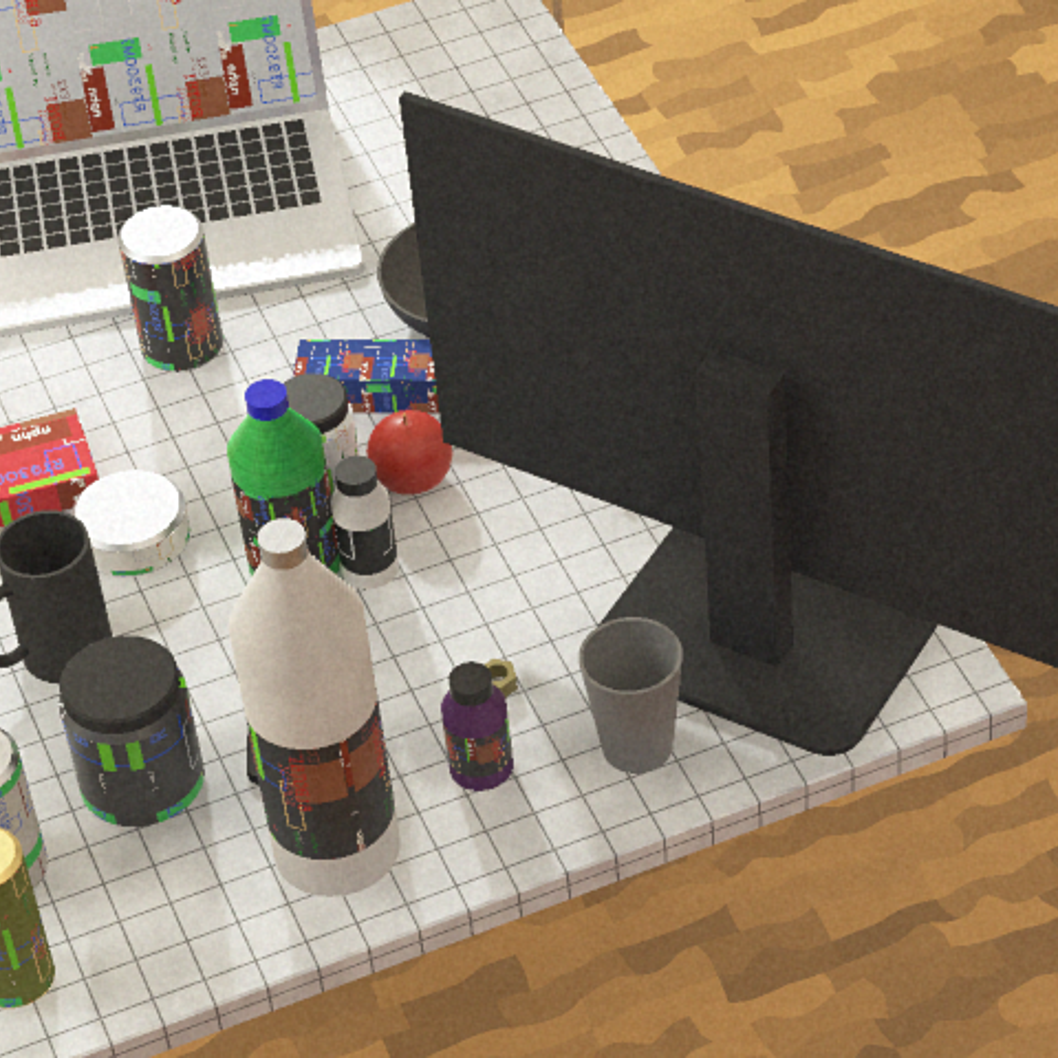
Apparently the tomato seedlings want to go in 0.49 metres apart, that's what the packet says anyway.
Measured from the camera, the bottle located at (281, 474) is 2.57 metres away.
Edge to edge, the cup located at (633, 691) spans 0.06 metres.
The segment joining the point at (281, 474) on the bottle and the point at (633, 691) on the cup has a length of 0.32 metres.
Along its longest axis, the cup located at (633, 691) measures 0.11 metres.
